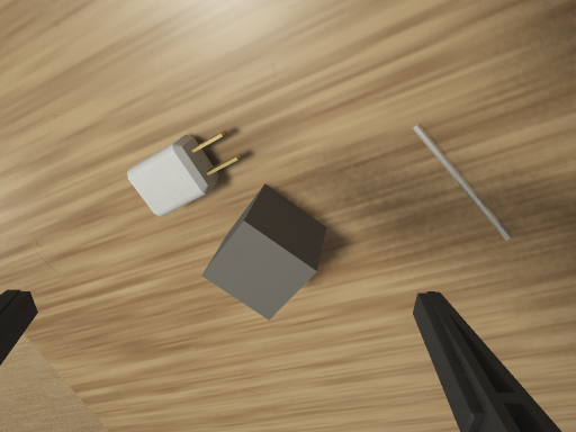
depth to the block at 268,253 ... 18 cm.
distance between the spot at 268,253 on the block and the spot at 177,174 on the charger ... 6 cm.
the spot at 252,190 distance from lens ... 21 cm.
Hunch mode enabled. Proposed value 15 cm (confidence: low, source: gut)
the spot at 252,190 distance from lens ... 21 cm.
